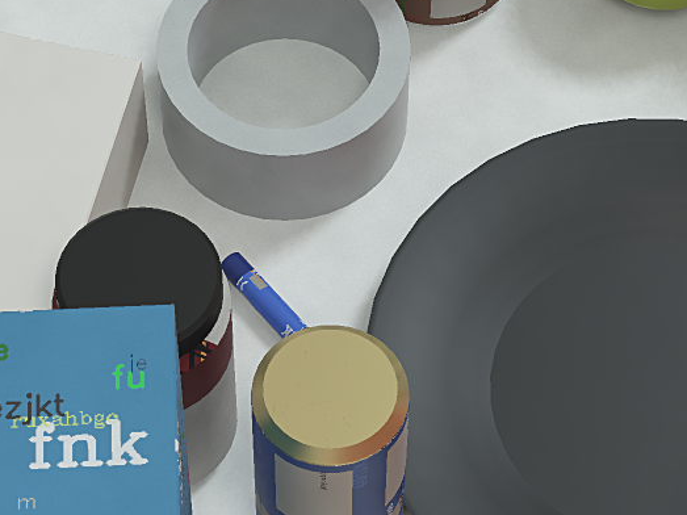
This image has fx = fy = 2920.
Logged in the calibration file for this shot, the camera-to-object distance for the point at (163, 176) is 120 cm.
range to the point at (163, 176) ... 120 cm
